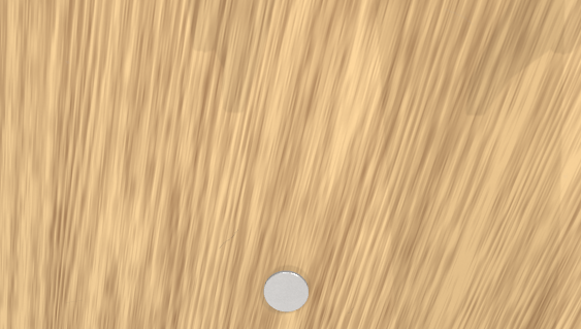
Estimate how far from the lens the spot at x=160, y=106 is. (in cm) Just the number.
16.2
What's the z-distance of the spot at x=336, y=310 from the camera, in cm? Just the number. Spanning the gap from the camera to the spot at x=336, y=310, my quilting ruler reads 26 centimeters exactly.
26
